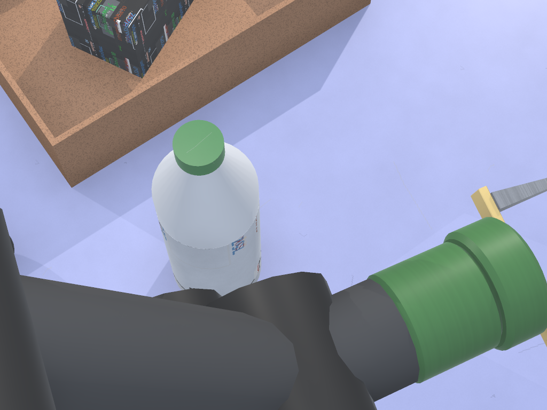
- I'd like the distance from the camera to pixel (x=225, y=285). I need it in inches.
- 28.5in, roughly.
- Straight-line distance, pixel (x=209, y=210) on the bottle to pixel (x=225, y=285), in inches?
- 4.7in or so.
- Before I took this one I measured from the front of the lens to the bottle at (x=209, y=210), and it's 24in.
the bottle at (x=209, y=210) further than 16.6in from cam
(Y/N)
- Y.
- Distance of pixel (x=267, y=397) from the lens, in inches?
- It's 20.4in away.
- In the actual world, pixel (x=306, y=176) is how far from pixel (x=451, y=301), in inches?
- I get 10in.
